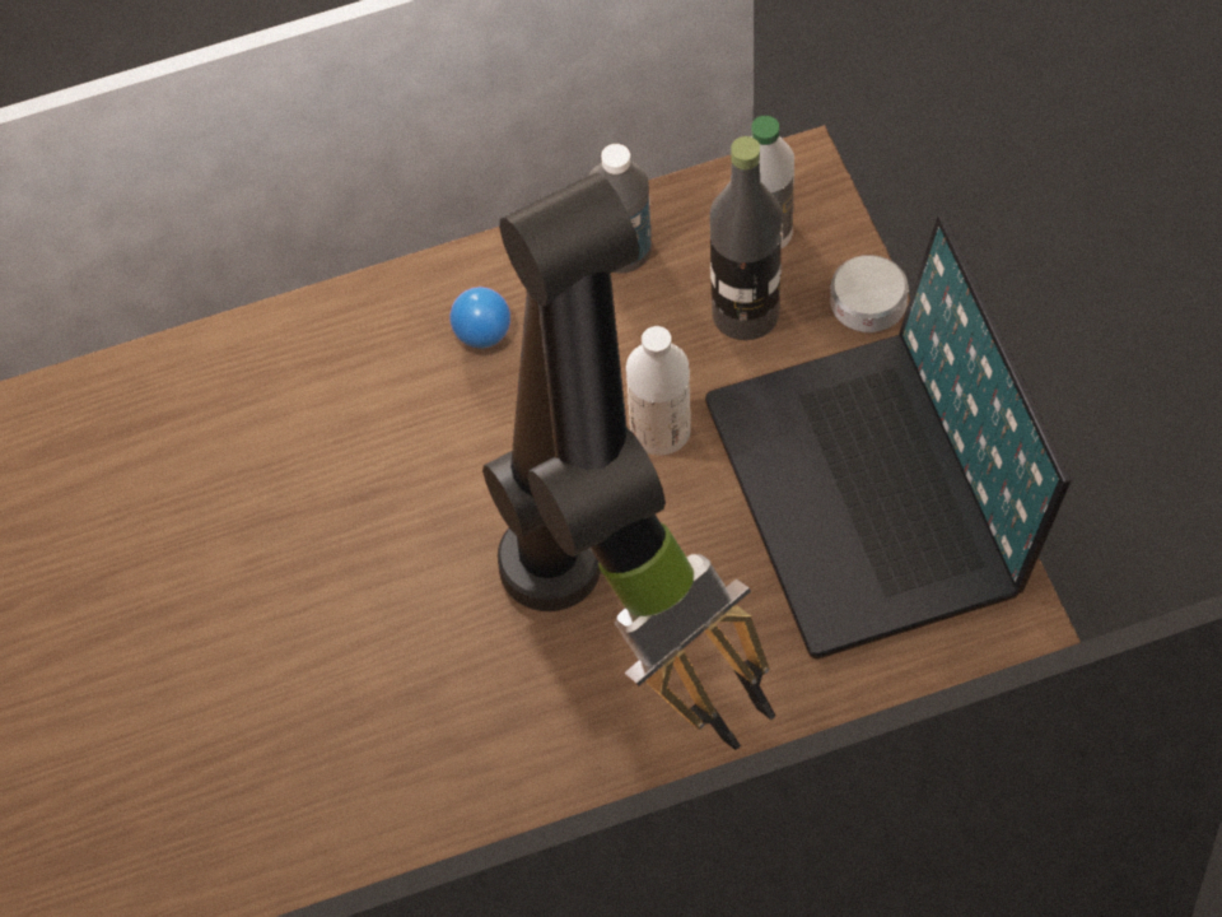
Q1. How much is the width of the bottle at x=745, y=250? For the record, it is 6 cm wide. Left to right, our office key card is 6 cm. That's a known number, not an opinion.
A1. 6 cm

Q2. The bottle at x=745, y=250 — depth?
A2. The camera is 268 cm from the bottle at x=745, y=250.

